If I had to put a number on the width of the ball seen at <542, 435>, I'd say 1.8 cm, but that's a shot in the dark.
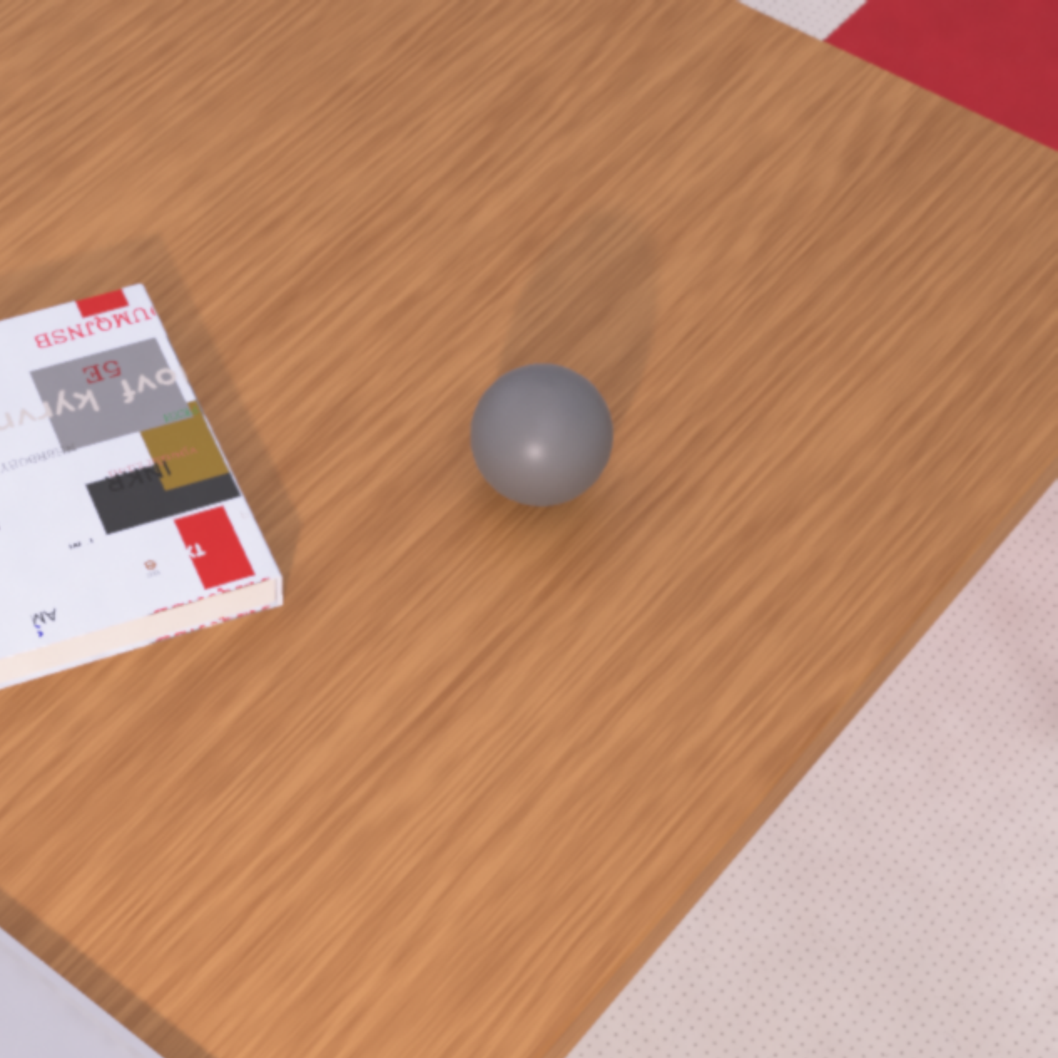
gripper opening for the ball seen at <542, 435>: 6 cm.
